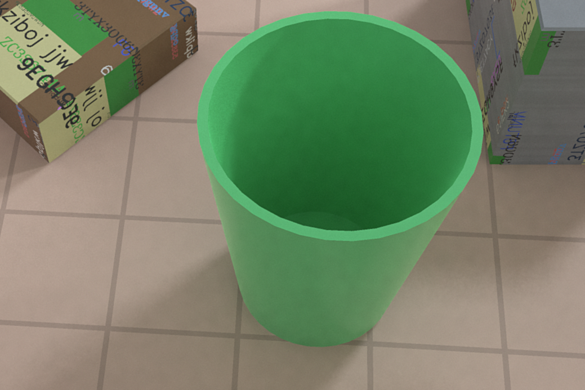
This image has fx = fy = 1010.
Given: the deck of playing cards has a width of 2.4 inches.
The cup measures 3 inches across.
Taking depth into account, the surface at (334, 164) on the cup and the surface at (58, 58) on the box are 4.5 inches apart.
